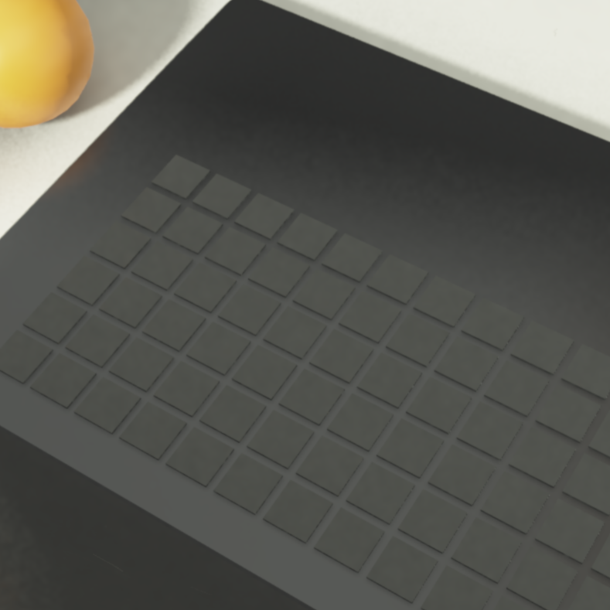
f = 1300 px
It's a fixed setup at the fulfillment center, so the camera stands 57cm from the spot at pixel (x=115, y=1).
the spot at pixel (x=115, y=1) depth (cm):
57
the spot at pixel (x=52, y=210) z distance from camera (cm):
49
